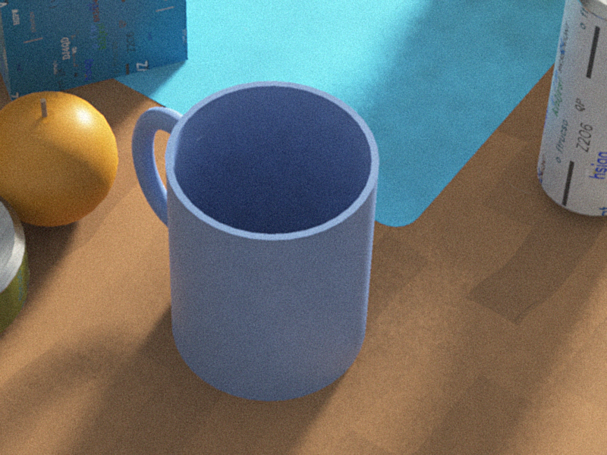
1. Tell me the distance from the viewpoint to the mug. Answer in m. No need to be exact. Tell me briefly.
About 0.82 m from the camera.
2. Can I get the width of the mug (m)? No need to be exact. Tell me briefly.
Approximately 0.09 m.
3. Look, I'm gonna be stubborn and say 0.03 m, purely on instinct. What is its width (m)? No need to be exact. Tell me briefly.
Close to 0.09 m.
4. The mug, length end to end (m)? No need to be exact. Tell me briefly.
0.14 m.
